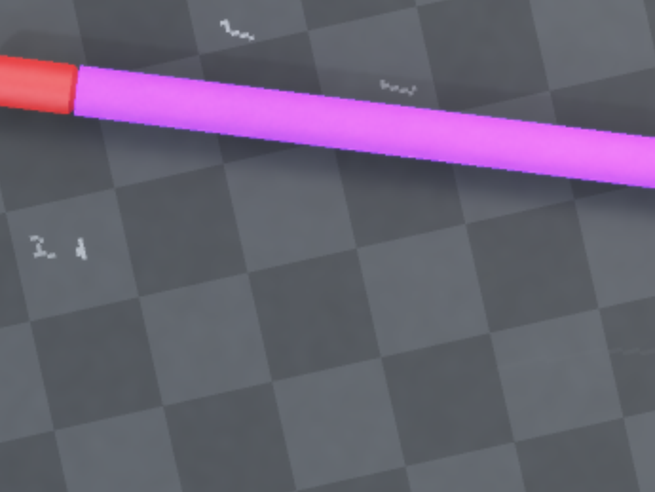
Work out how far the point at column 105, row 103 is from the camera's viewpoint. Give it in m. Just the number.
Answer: 0.783
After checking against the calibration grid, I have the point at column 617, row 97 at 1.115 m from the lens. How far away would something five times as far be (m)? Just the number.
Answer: 5.575
